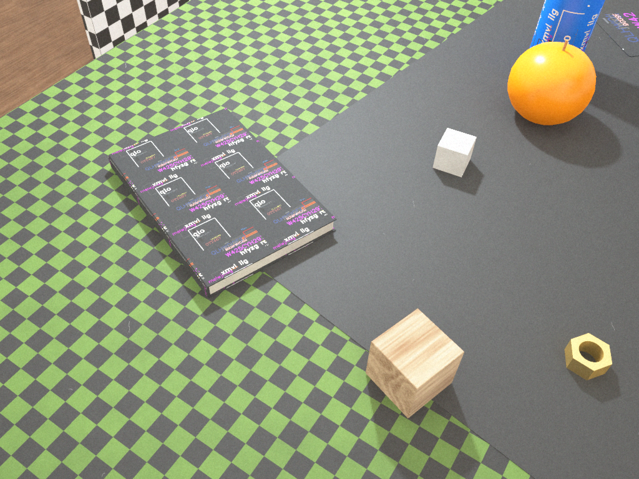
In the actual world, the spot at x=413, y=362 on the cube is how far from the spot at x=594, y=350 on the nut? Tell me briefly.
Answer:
Around 14.2 cm.
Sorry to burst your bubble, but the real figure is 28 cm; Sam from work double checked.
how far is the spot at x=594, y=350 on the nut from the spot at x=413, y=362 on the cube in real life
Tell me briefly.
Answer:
28 cm
